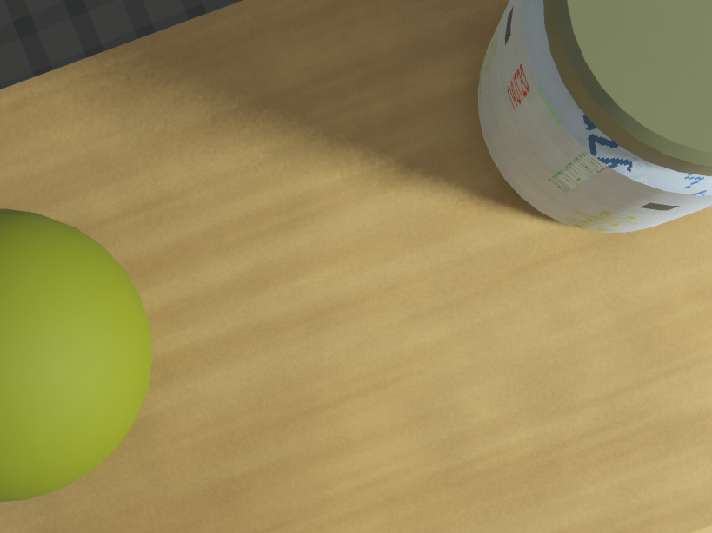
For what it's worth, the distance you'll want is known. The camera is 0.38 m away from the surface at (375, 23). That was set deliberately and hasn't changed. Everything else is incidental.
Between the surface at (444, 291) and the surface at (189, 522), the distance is 0.1 m.
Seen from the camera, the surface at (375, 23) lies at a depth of 0.38 m.
